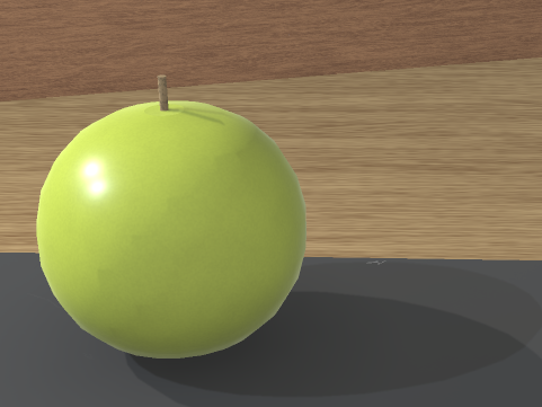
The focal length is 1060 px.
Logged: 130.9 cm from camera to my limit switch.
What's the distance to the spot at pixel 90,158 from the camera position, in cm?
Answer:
Its depth is about 29.8 cm.
